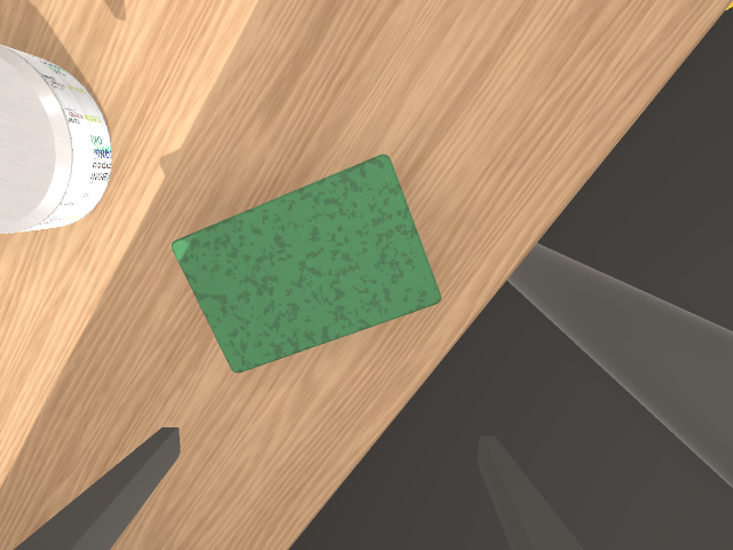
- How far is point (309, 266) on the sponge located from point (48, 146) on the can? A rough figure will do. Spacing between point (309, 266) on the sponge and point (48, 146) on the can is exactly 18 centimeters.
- It comes to 18 centimeters.
